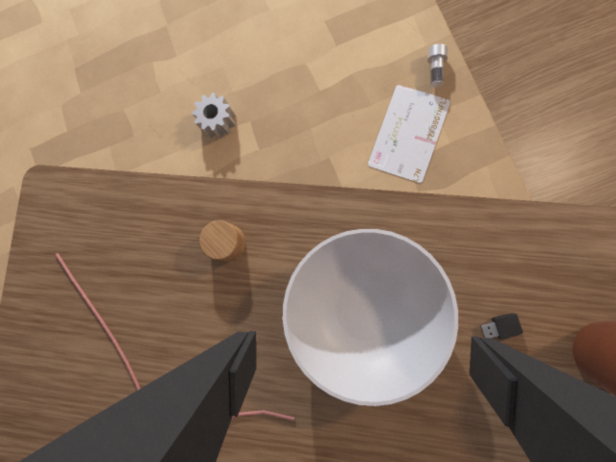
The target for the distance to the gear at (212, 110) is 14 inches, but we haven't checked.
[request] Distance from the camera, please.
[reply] 15.4 inches
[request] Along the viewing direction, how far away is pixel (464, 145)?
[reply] 14.6 inches
